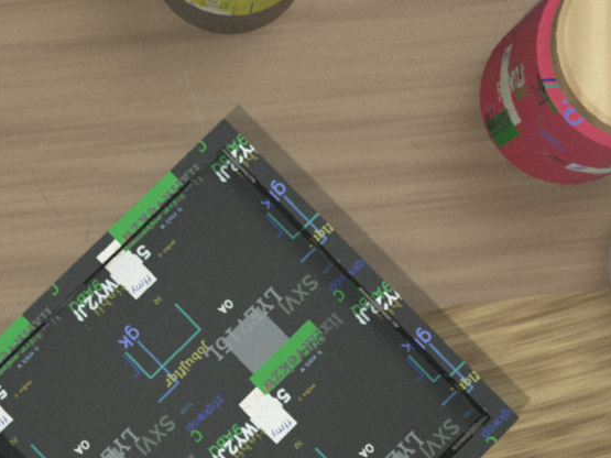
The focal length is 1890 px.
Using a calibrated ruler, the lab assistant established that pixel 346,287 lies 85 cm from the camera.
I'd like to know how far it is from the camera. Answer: 85 cm.
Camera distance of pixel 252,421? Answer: 84.3 cm.
